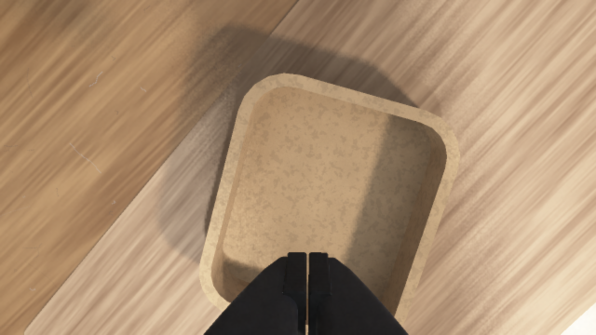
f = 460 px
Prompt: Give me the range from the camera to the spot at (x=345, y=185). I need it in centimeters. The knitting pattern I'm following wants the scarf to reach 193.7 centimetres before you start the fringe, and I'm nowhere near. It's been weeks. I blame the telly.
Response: The depth is 28.6 centimetres.

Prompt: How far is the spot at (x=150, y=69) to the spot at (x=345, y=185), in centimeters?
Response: They're about 13.9 centimetres apart.

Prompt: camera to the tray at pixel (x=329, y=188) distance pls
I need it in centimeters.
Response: I'd say 28.6 centimetres.

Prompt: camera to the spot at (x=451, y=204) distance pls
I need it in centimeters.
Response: Its depth is about 28.9 centimetres.

